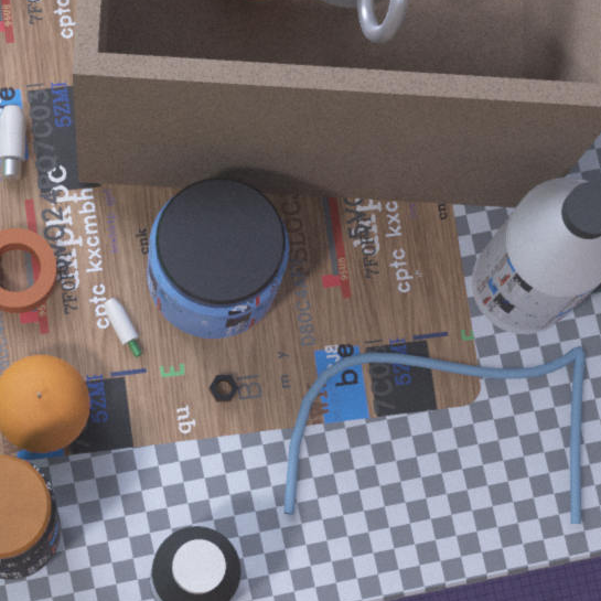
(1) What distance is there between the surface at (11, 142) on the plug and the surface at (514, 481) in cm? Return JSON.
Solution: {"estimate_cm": 38.6}
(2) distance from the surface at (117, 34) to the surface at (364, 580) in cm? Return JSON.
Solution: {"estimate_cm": 38.9}
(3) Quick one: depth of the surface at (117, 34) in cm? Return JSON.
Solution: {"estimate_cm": 132.2}
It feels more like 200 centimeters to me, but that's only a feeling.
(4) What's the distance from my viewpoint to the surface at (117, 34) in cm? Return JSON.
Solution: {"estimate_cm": 132.2}
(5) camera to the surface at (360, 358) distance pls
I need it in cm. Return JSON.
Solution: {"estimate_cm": 128.8}
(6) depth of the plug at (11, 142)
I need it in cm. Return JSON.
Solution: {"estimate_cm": 128.6}
